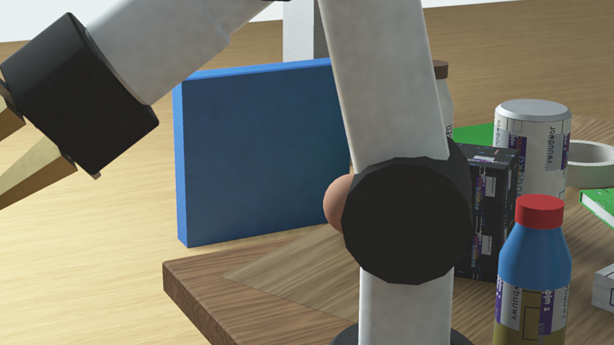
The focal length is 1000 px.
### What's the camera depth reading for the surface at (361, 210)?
Around 22.6 inches.

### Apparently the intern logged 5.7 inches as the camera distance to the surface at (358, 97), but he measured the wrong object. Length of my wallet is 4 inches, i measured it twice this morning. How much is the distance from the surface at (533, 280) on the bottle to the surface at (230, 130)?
Straight line: 73.1 inches.

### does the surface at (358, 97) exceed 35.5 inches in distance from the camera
No

